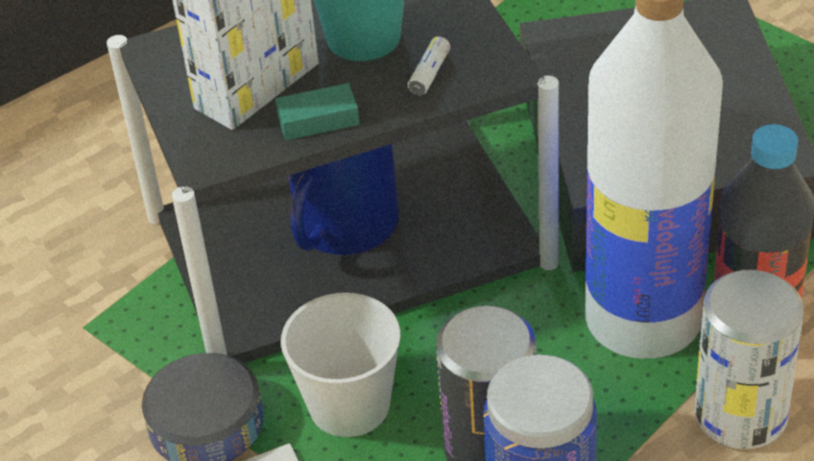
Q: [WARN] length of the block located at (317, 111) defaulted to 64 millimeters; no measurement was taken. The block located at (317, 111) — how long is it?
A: ~54 millimeters.
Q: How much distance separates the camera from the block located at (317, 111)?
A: ~1222 millimeters.
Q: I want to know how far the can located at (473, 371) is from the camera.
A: ~1153 millimeters.
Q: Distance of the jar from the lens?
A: ~1097 millimeters.
